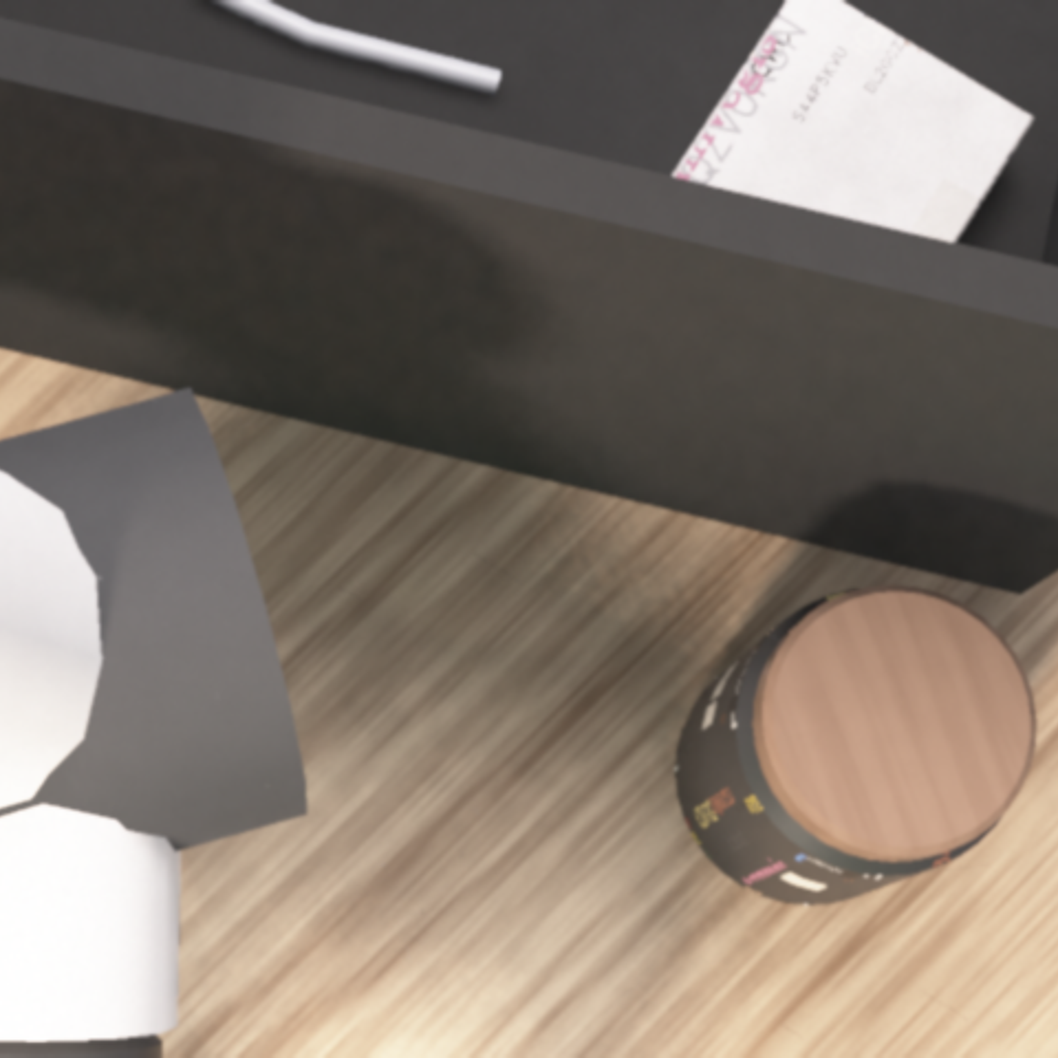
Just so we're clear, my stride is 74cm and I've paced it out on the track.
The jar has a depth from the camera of 69cm.
